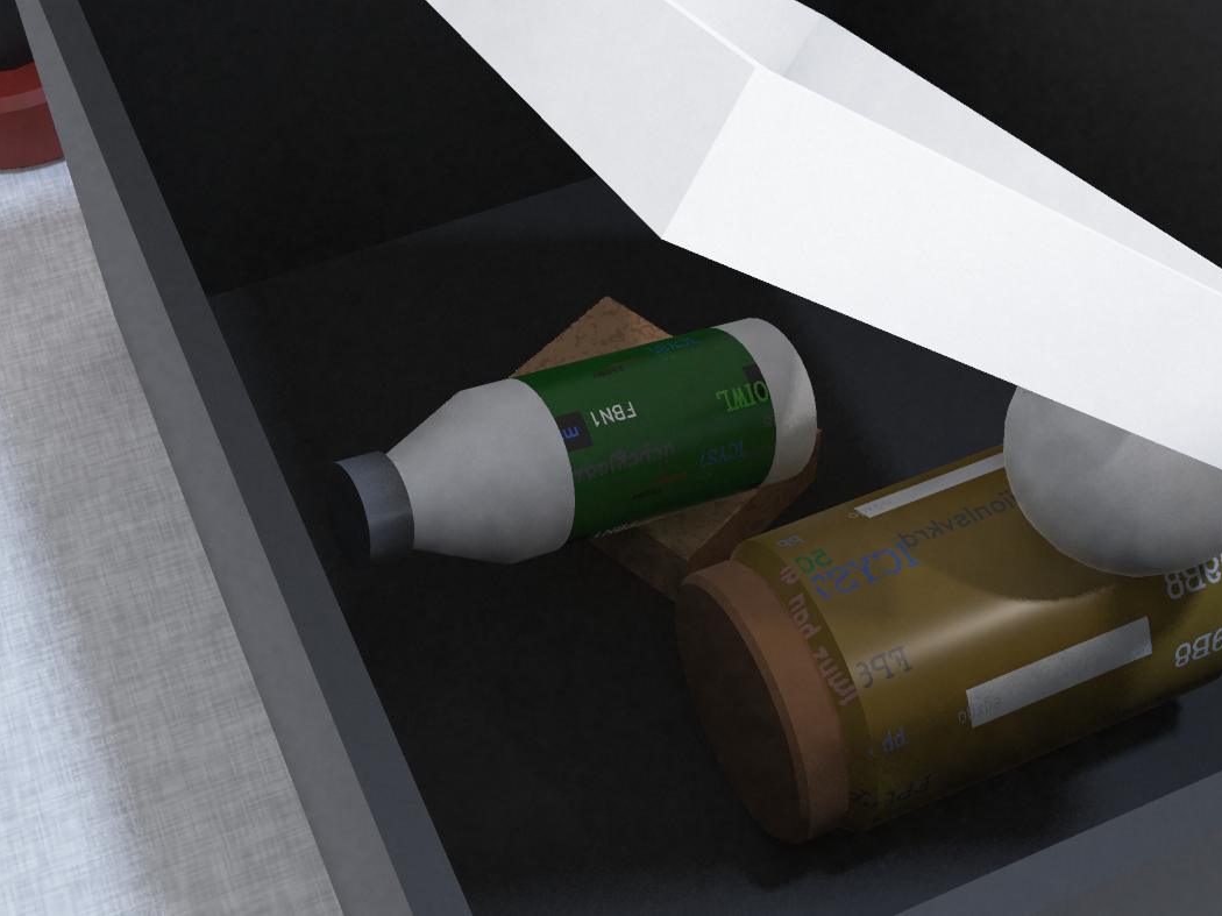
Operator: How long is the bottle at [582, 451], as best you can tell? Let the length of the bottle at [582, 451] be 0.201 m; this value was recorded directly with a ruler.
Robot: 0.201 m
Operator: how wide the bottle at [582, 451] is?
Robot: Around 0.067 m
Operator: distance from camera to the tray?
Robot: Around 0.409 m
